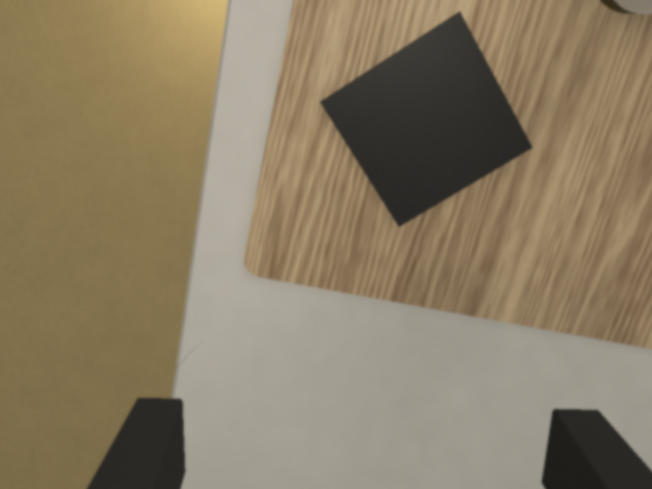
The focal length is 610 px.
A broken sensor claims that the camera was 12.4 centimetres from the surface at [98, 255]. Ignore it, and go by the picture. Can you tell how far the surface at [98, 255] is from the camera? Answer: 113.6 centimetres.
